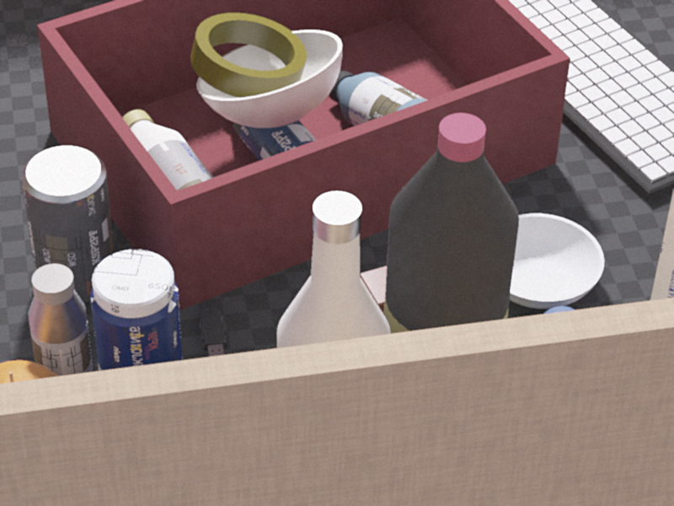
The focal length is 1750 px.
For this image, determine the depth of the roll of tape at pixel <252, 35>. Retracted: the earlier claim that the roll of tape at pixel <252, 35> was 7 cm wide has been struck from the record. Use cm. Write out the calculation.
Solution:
True span ≈ 9.5 cm
Endpoints: (194, 43), (302, 70)
Apparent span = √((302 − 194)² + (70 − 43)²) = 111 px
Depth = focal length × true span ÷ apparent span = 1750 × 9.5 ÷ 111 = 149.8 cm
